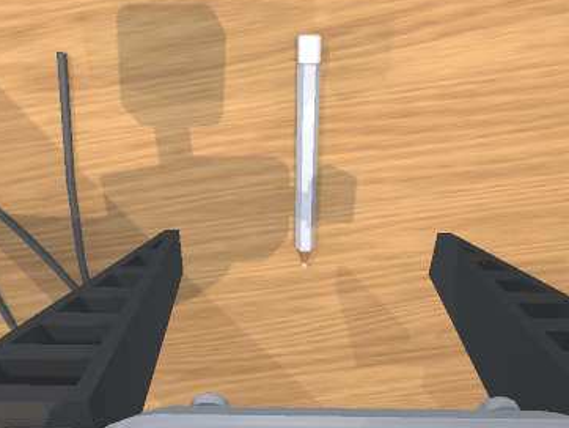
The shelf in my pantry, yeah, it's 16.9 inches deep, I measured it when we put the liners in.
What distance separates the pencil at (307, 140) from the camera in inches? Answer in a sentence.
The distance between the lens and the pencil at (307, 140) is 7.7 inches.

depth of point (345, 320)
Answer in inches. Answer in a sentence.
Point (345, 320) has a depth from the camera of 10.3 inches.

